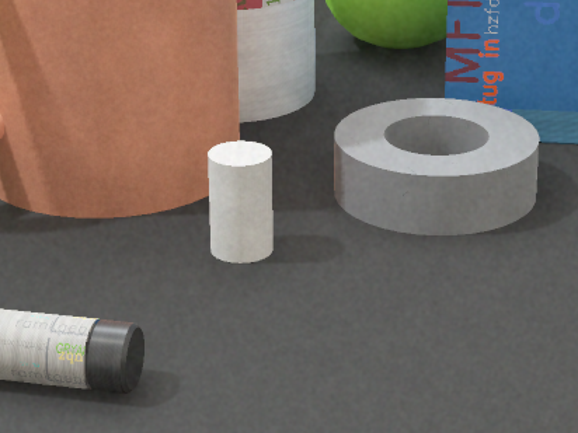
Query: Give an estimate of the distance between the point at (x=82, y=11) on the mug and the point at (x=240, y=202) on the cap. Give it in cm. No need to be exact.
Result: 7 cm.
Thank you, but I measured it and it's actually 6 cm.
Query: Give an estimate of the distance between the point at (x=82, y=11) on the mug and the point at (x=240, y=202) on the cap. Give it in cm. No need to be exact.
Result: 6 cm.
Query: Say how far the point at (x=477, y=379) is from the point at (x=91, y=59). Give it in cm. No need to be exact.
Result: 13 cm.
